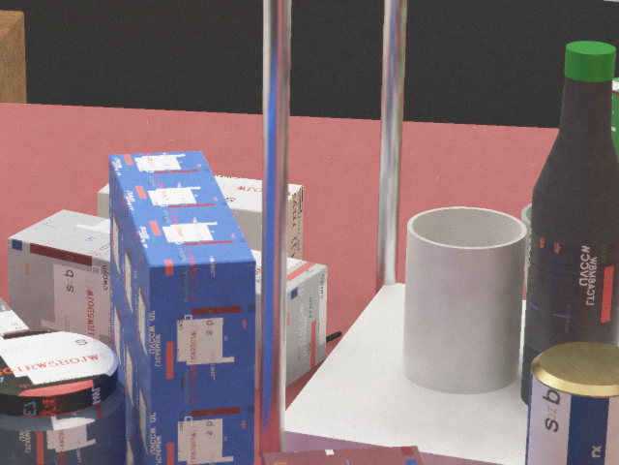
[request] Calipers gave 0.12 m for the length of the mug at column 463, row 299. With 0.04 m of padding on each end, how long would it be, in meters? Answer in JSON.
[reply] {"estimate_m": 0.2}
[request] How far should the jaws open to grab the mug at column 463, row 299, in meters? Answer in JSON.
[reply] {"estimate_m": 0.07}
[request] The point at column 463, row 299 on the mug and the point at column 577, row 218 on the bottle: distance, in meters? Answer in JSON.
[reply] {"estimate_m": 0.09}
